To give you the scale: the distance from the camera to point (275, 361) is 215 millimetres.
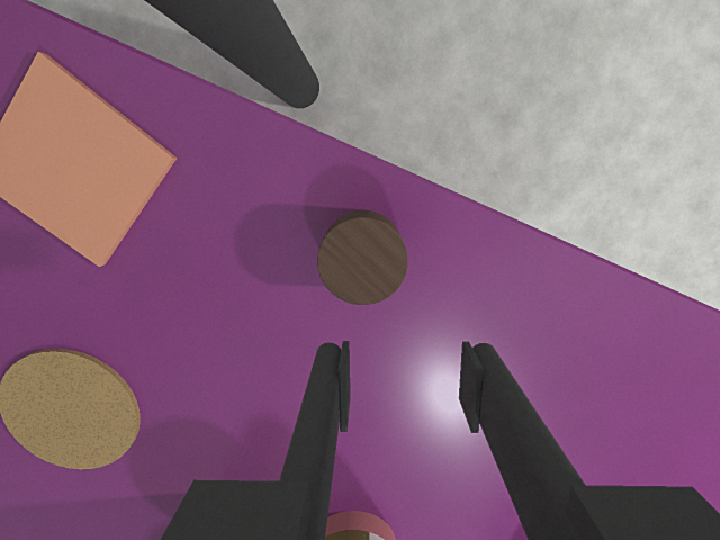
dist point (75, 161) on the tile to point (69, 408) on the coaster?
141 millimetres
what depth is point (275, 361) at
215 millimetres
